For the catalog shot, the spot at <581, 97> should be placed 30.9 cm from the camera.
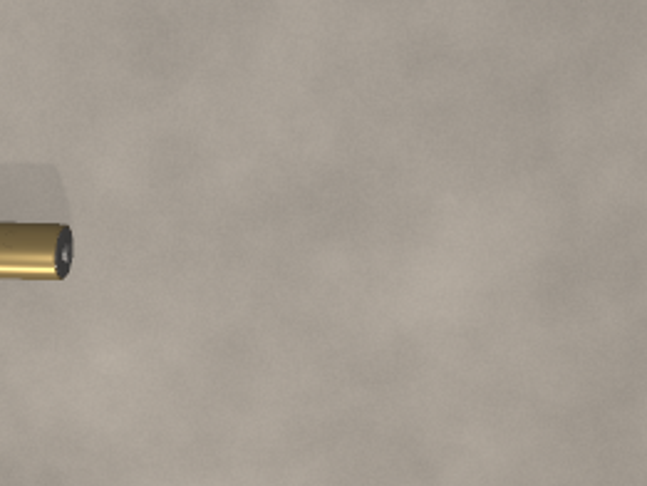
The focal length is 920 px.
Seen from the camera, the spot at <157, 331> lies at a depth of 25.5 cm.
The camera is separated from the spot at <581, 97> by 22.7 cm.
